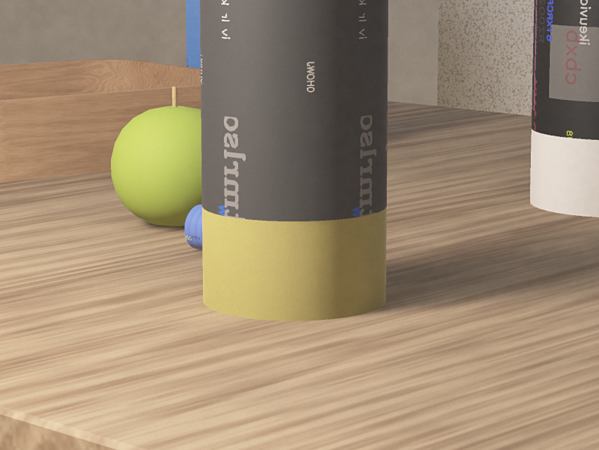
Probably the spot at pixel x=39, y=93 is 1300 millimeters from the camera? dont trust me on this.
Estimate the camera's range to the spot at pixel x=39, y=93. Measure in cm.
131.7 cm.
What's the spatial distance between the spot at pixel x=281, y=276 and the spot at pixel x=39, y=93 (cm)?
59.8 cm.
